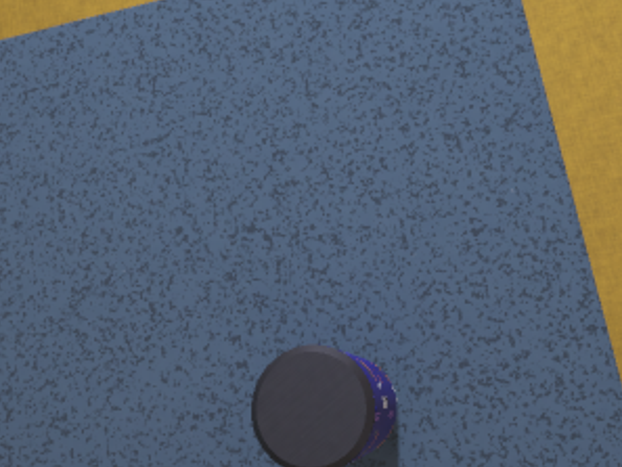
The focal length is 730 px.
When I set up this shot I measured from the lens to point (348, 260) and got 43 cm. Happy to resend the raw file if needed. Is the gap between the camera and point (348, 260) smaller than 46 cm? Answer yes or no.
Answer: Yes.
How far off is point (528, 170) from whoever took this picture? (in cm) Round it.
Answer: 42 cm.
